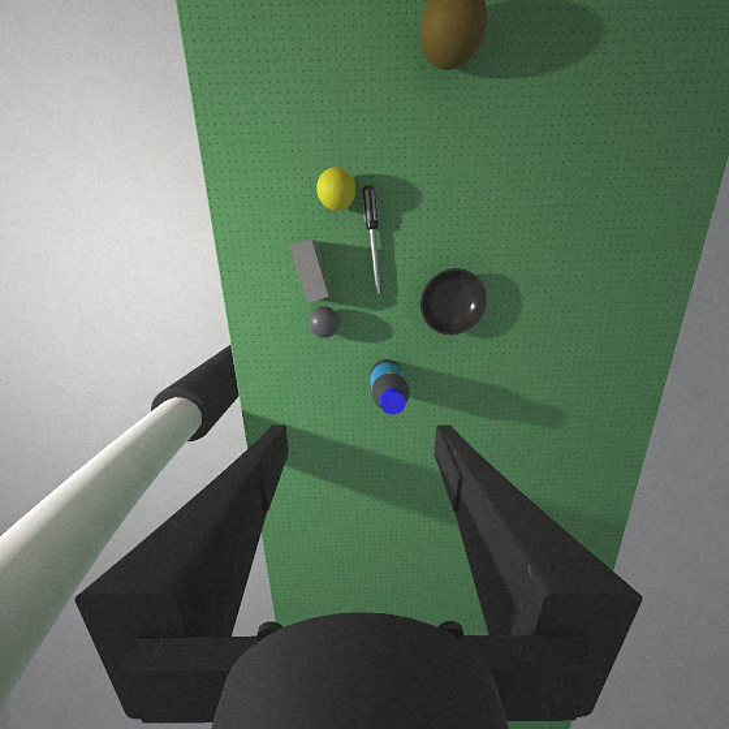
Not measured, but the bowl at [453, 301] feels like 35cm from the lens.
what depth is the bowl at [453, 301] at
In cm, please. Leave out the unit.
45.5
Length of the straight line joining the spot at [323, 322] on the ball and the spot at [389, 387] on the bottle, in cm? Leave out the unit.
12
